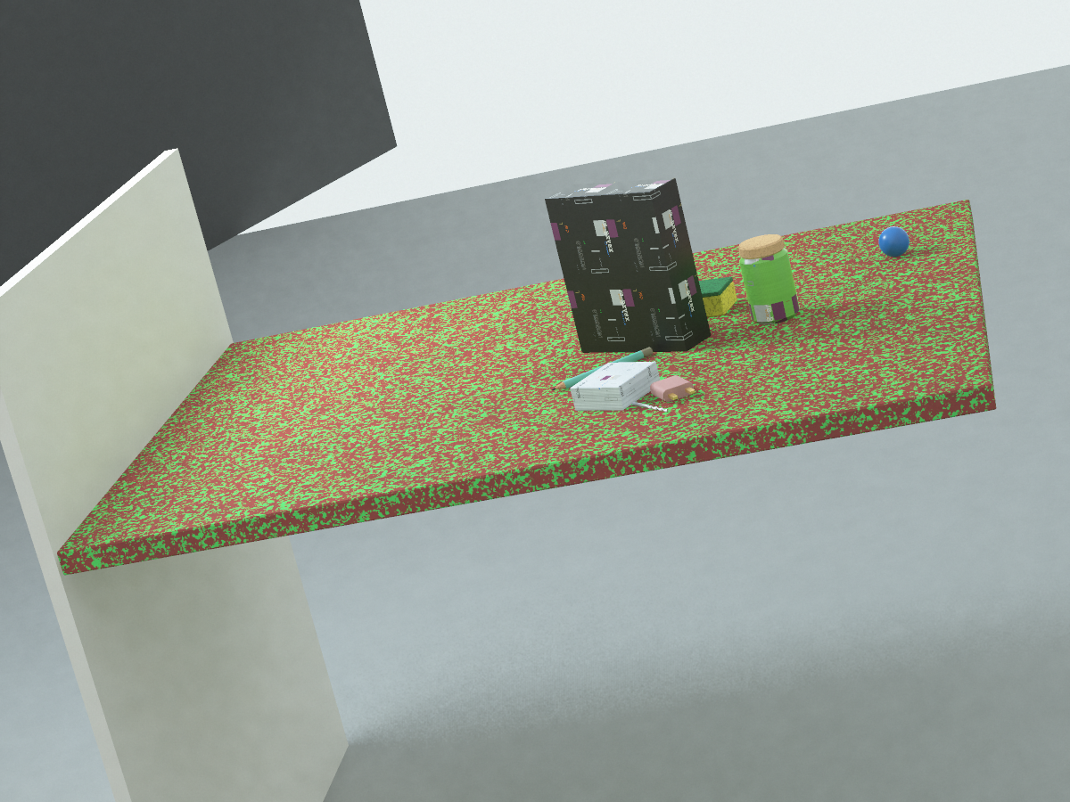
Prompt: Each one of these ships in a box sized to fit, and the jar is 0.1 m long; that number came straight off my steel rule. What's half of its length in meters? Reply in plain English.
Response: That would be 0.05 m.

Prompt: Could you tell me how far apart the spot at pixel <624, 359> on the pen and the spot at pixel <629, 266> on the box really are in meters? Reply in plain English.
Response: The 3D distance between the spot at pixel <624, 359> on the pen and the spot at pixel <629, 266> on the box comes to 0.1 m.

